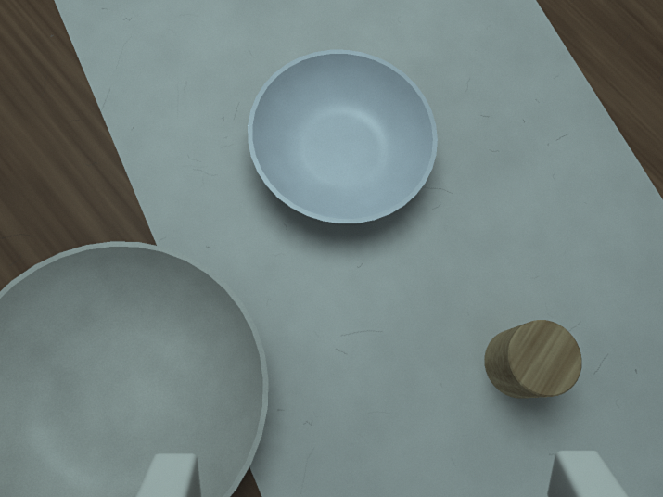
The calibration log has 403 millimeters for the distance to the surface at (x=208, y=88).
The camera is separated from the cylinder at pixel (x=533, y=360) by 329 millimeters.
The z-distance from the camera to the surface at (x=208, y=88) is 403 millimeters.
